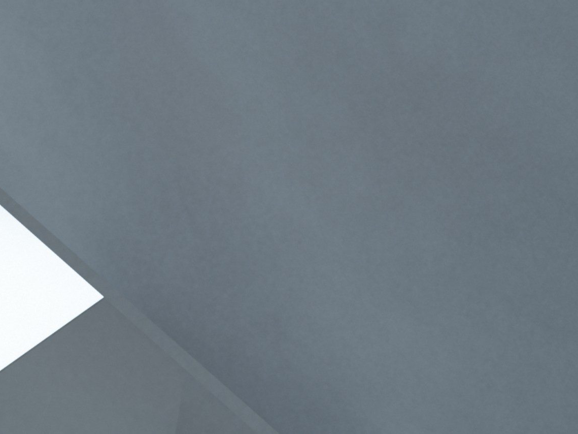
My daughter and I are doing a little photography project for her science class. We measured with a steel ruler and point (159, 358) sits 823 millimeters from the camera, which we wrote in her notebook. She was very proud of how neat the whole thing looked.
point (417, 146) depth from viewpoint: 536 millimeters
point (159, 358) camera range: 823 millimeters
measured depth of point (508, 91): 496 millimeters
